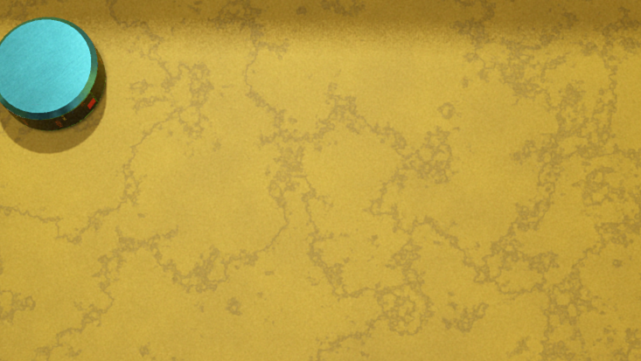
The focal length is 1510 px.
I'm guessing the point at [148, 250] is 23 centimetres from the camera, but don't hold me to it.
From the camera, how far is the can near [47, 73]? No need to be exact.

117 centimetres.

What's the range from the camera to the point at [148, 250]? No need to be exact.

116 centimetres.

